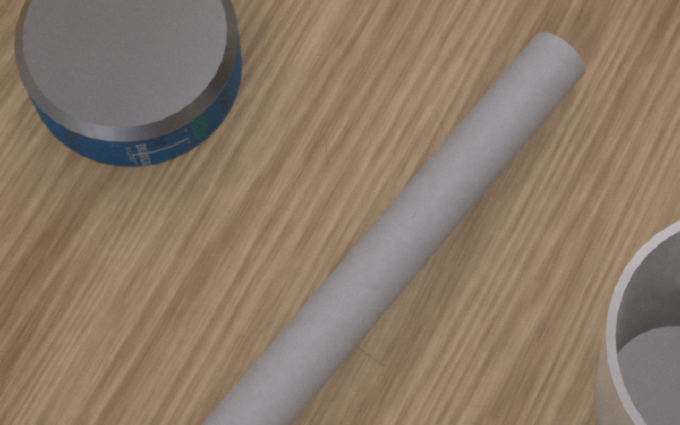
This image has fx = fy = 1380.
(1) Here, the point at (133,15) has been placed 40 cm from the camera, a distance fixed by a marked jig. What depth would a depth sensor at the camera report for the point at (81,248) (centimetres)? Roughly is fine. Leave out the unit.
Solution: 41
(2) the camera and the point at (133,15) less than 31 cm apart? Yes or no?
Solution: no
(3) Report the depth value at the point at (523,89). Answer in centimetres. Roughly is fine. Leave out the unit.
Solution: 40
